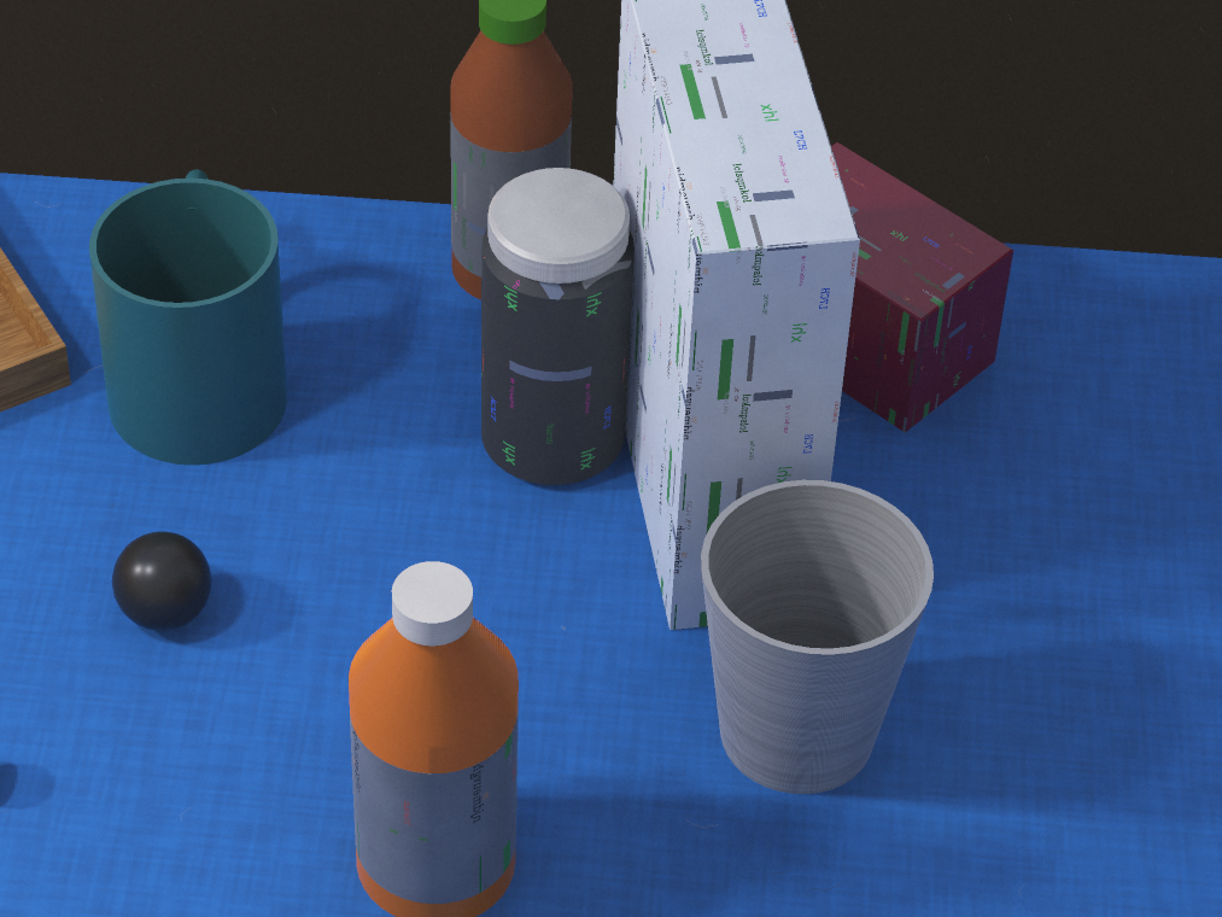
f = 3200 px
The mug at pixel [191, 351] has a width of 8 cm.
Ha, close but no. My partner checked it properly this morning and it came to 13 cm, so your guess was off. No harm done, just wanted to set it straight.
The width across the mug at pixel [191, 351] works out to 13 cm.
